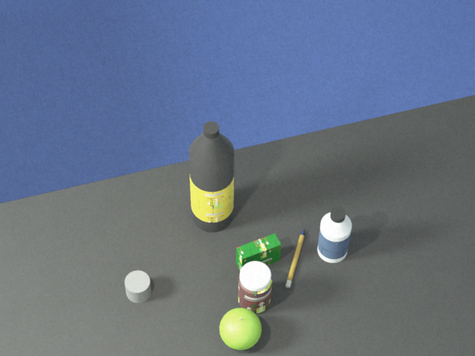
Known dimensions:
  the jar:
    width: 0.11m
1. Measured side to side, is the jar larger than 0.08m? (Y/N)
Y.
